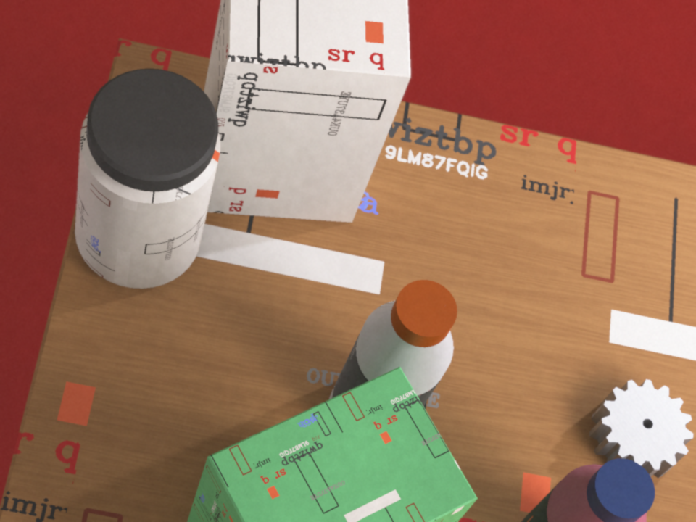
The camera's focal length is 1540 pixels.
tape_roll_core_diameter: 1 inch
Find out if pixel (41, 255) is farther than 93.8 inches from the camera No
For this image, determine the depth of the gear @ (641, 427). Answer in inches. 33.9 inches
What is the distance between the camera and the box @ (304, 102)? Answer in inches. 31.1 inches
